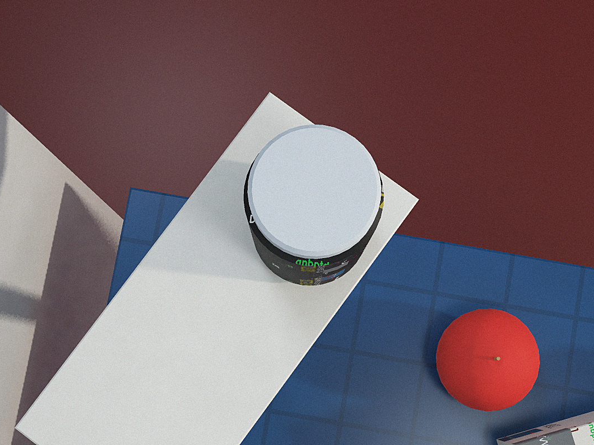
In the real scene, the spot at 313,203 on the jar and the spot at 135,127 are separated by 111 cm, point to point.
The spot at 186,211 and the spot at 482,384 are 28.4 cm apart.
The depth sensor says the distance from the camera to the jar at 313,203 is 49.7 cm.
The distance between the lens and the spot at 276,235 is 49.5 cm.
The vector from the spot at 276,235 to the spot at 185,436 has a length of 17.3 cm.
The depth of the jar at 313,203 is 49.7 cm.
